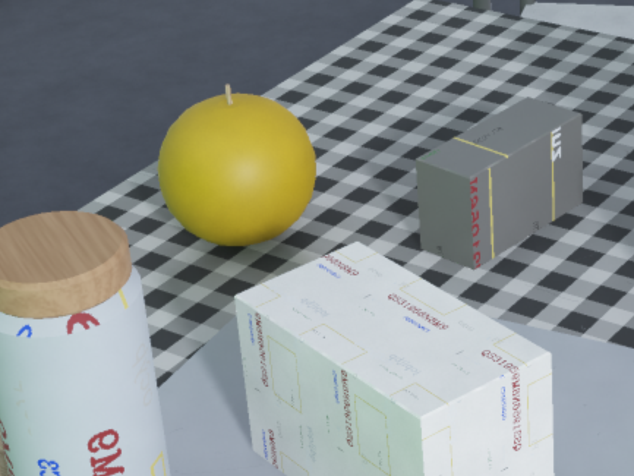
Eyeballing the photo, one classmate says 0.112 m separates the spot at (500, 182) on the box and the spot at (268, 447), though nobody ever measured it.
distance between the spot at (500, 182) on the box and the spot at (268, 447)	0.207 m
